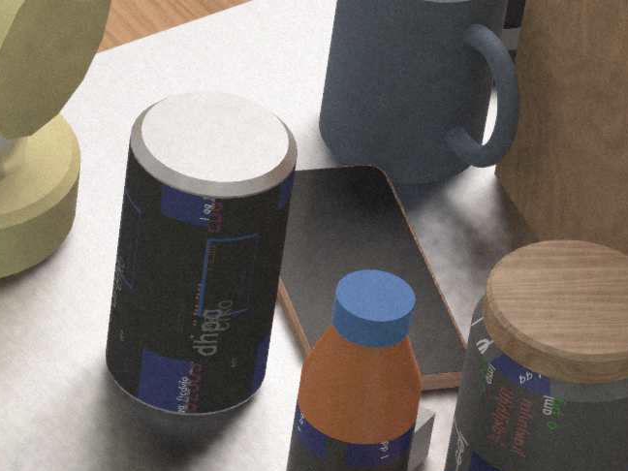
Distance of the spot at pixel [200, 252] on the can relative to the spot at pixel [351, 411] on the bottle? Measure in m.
0.11
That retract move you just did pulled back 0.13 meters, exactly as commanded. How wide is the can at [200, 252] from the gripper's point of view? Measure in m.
0.06
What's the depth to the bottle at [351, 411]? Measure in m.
1.63
